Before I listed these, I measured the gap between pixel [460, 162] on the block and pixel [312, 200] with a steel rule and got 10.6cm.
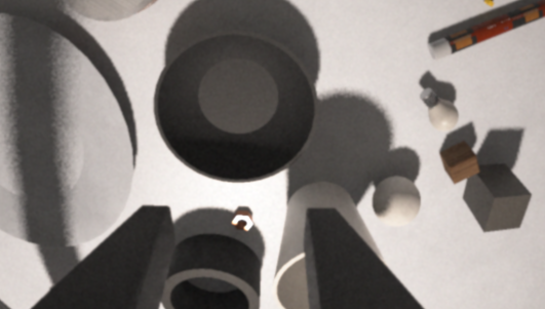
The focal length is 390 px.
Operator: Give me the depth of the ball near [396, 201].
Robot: 25.2cm
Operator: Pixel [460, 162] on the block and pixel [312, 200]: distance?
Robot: 10.6cm
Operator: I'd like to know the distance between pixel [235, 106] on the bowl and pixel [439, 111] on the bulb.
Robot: 13.2cm
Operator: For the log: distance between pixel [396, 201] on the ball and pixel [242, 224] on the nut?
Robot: 11.7cm
